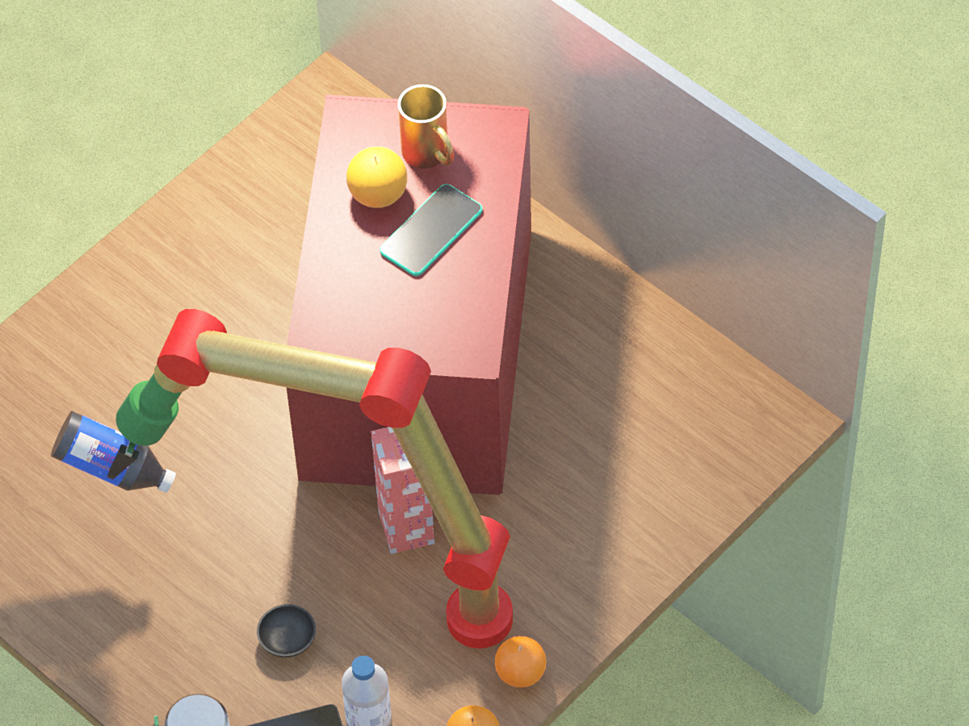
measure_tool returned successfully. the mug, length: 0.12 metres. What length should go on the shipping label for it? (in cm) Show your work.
Real span = 12.0 cm (your figure)
So the length is 12.0 cm.
